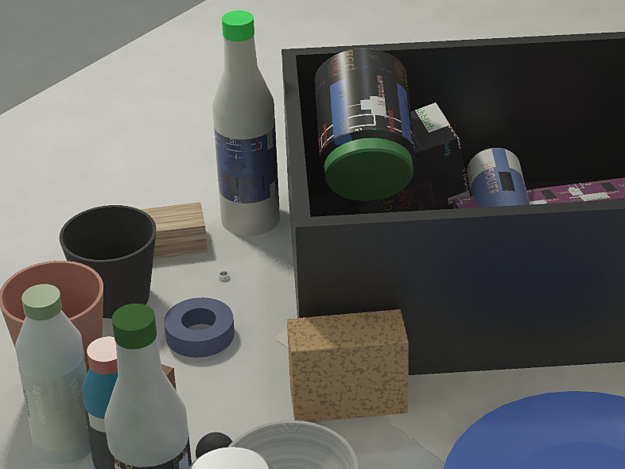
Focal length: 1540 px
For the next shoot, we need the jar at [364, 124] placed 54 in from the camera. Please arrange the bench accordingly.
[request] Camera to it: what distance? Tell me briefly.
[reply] 54.1 in from the camera.
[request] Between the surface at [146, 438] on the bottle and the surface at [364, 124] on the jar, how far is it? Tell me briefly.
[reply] Approximately 15.5 in.
